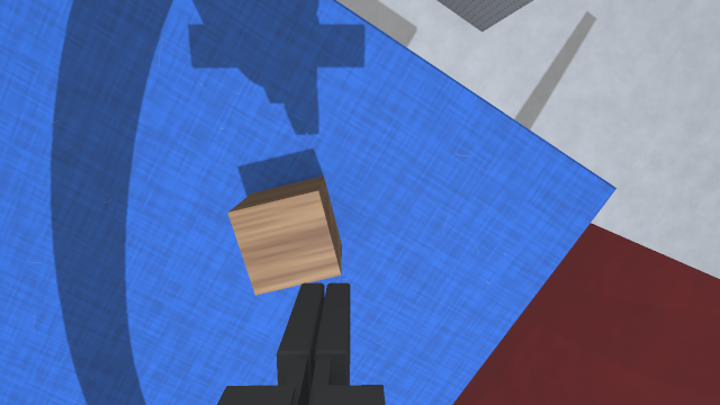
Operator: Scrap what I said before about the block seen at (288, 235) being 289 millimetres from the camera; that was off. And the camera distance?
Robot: The block seen at (288, 235) sits 231 millimetres from the camera.
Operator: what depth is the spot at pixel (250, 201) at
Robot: The depth at the spot at pixel (250, 201) is 245 millimetres.
